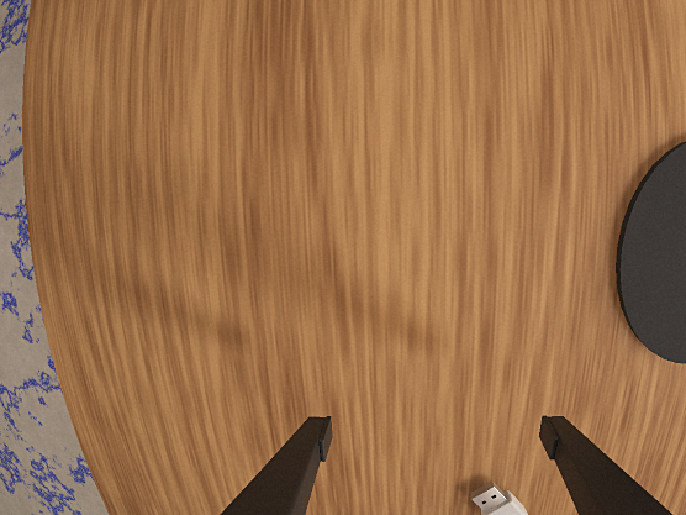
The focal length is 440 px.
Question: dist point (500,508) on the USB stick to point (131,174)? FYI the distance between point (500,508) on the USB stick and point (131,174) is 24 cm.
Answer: 24 cm

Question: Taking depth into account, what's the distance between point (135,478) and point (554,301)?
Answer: 25.2 cm

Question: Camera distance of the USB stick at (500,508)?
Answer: 19 cm

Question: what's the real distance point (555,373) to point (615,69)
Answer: 13.9 cm

